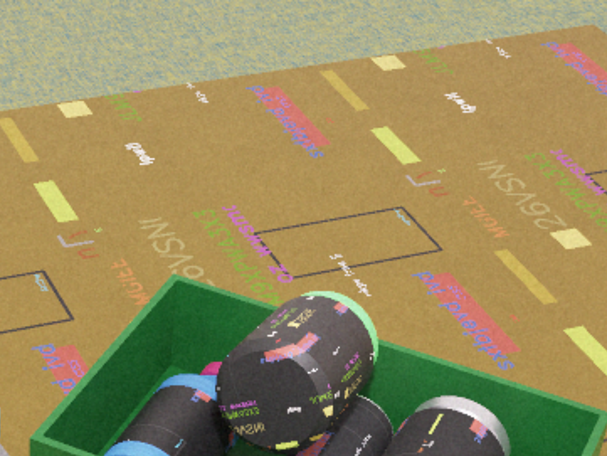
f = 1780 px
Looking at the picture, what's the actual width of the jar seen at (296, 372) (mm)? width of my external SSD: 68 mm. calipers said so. 70 mm
